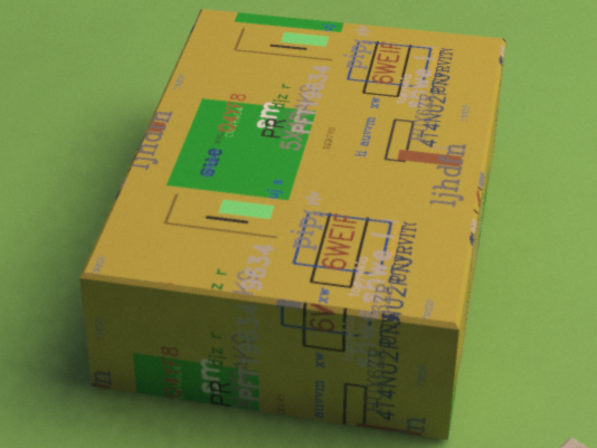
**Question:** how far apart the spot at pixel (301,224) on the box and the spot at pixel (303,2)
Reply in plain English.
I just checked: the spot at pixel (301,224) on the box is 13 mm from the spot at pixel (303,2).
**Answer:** It looks closer to 12.9 centimeters, so I'd double-check that 13 mm.

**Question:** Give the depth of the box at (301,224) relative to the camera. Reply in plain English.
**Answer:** 28.2 centimeters or so.

